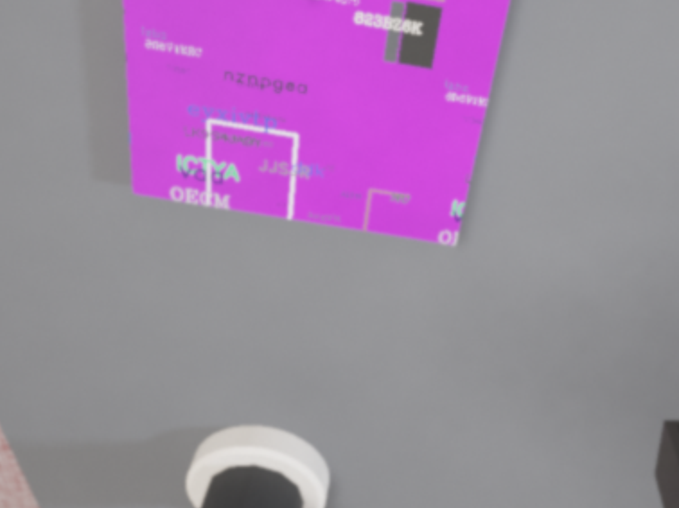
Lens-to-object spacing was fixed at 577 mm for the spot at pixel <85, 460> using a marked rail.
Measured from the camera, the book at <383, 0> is 349 mm away.
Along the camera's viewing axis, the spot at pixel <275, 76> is 378 mm out.
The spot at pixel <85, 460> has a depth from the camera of 577 mm.
